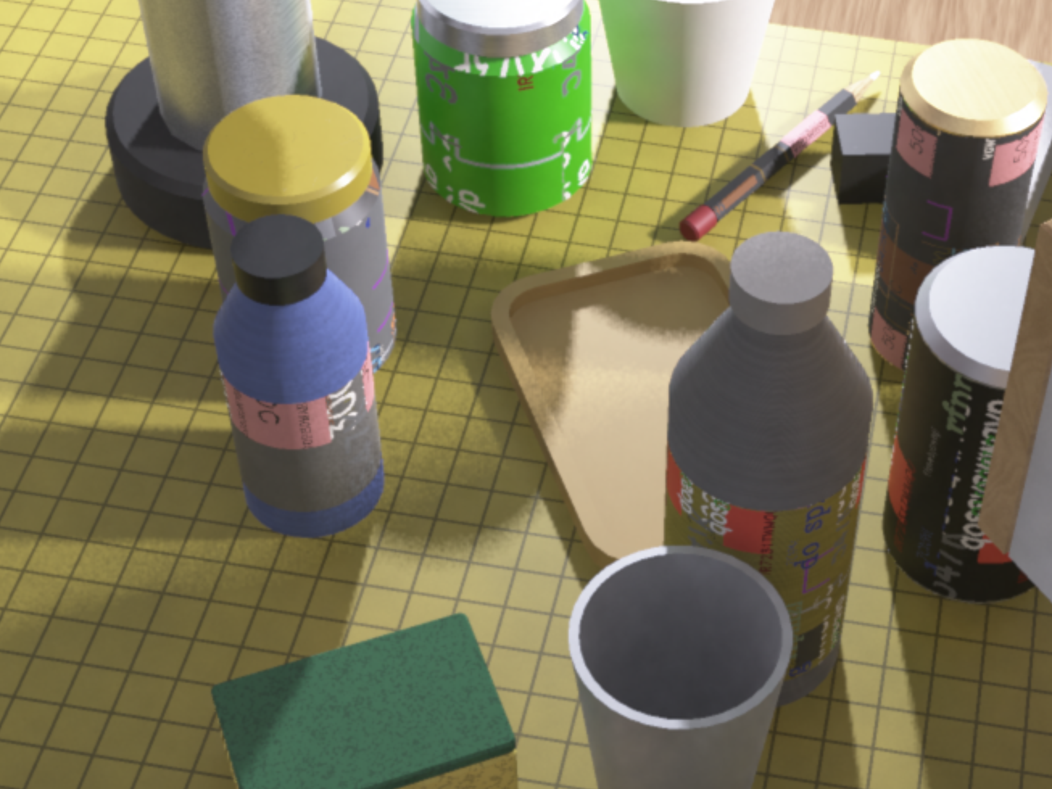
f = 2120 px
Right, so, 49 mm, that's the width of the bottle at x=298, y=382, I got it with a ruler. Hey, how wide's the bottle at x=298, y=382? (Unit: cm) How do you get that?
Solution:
Real size = 4.9 cm (your figure)
No estimate is needed, so the answer is 4.9 cm.
